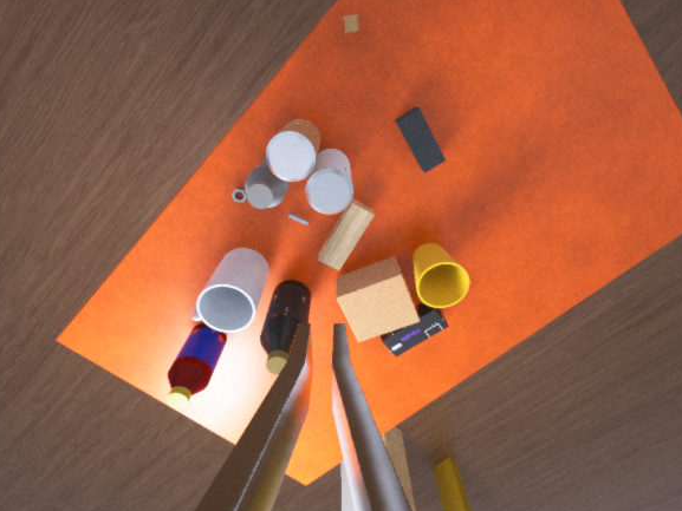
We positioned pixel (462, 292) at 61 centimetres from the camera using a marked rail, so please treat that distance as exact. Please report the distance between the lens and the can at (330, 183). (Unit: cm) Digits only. 47.3
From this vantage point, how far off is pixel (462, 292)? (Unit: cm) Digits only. 61
